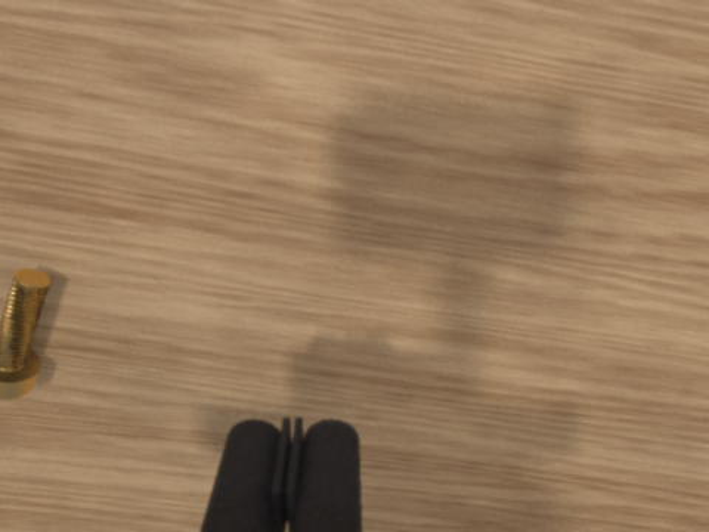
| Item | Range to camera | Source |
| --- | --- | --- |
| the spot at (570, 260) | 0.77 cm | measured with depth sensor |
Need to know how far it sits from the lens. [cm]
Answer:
Roughly 17.2 cm. The 0.77 cm figure must have the wrong number or unit.
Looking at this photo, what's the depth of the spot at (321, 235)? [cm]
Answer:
16.6 cm
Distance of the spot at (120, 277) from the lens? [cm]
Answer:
17.1 cm
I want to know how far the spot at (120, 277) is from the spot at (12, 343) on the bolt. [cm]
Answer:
3.7 cm
